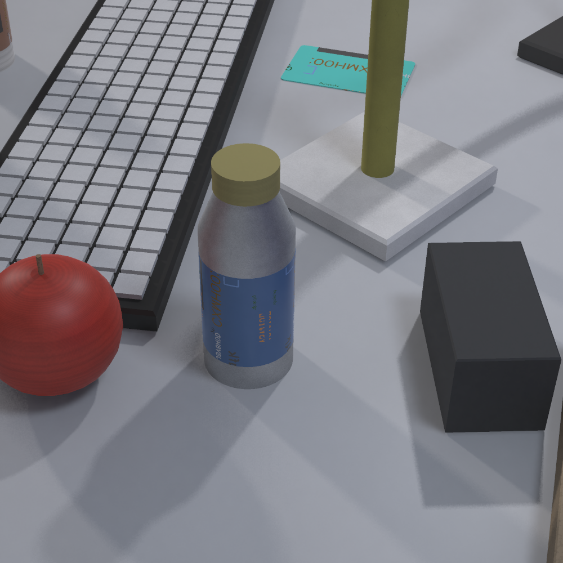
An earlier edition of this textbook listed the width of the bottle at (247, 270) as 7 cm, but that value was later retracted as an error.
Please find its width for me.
About 4.3 cm.

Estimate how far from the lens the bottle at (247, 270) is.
About 48.3 cm.

